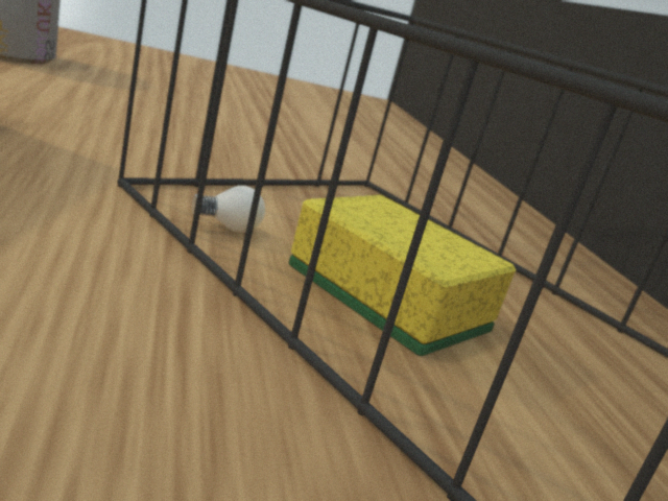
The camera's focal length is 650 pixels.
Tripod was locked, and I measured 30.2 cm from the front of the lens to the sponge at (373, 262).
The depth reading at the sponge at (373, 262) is 30.2 cm.
